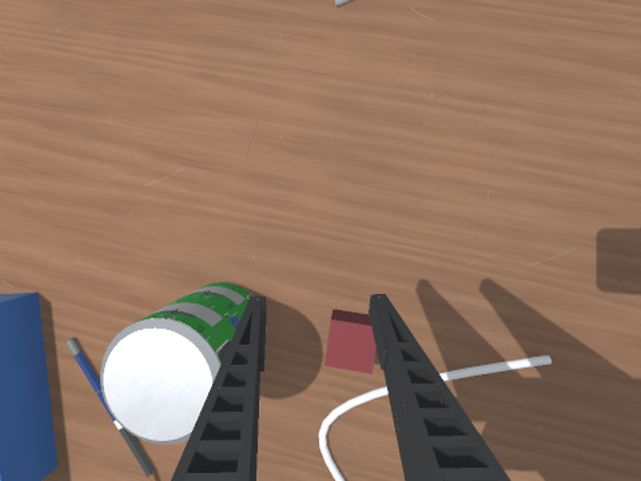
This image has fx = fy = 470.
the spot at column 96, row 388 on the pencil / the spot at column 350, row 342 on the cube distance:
20.5 cm.
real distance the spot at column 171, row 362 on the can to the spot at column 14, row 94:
26.9 cm.
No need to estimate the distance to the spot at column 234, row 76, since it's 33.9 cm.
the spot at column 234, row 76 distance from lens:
33.9 cm.
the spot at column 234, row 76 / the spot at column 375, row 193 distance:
13.2 cm.
